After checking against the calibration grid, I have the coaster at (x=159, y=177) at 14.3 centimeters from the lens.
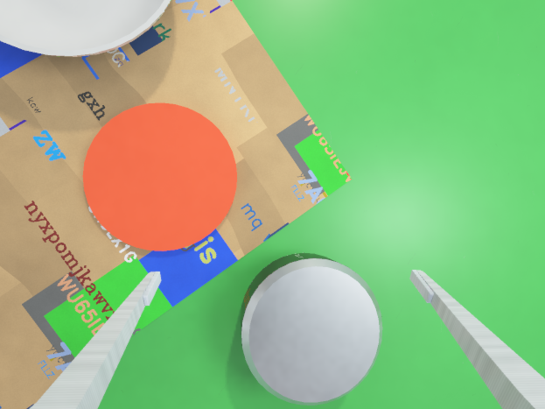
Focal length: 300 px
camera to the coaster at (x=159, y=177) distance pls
14.3 centimeters
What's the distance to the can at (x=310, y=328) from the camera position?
roughly 12.7 centimeters
